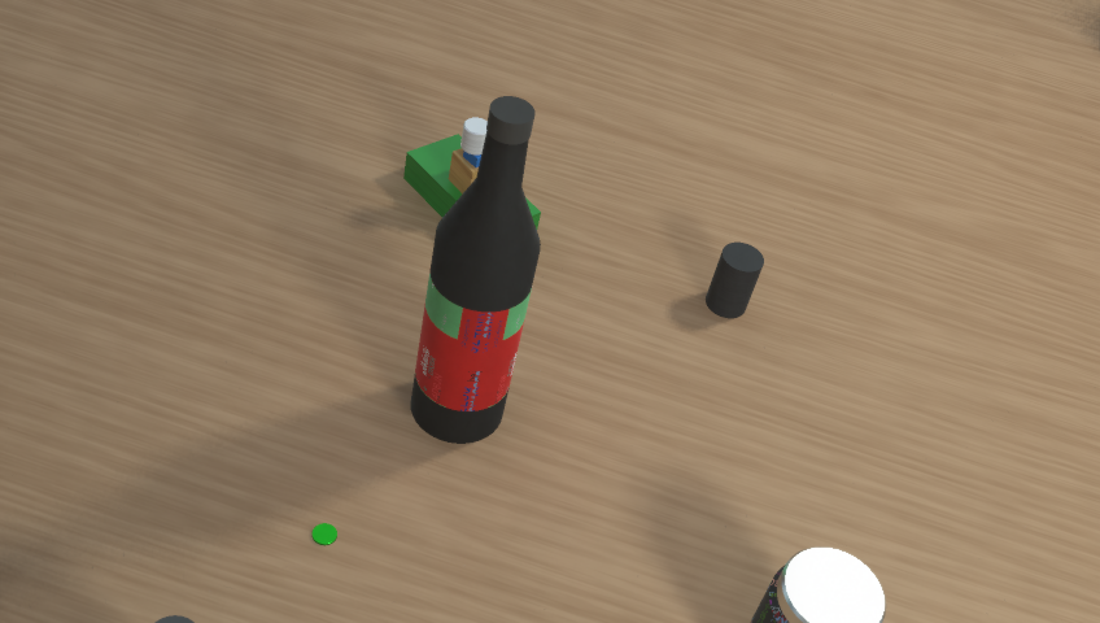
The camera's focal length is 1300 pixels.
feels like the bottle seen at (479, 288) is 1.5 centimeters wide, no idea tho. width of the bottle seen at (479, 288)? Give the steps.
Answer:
Distance from the camera ≈ 92.9 cm
Endpoints: (432, 261), (533, 278)
Apparent size = sqrt((533 - 432)^2 + (278 - 261)^2) = 102 px
True size = distance from the camera * apparent size / focal length = 92.9 * 102 / 1300 = 7.3 cm
